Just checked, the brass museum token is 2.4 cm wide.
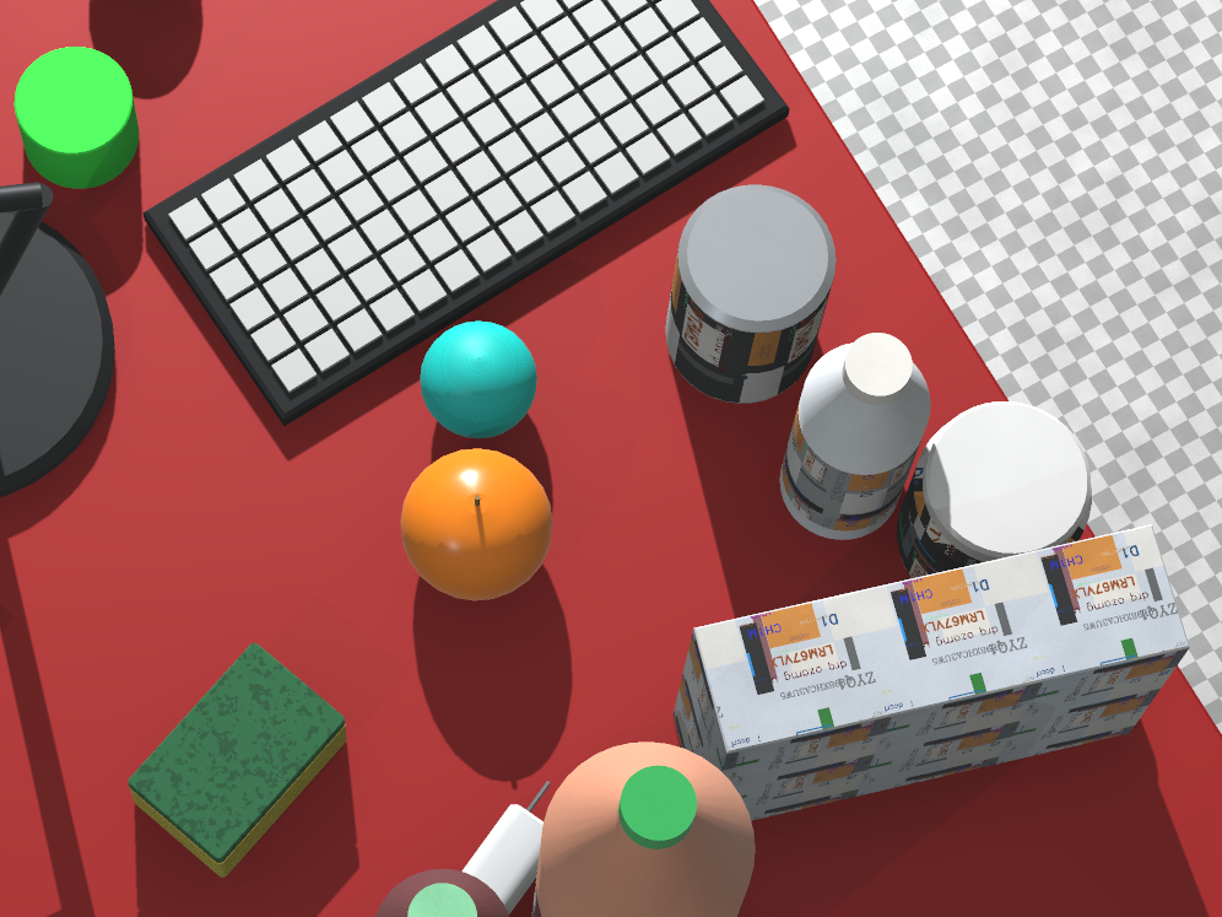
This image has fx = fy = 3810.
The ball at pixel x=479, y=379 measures 6 cm across.
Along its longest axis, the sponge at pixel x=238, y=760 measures 9 cm.
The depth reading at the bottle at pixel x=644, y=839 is 149 cm.
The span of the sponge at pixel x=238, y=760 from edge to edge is 6 cm.
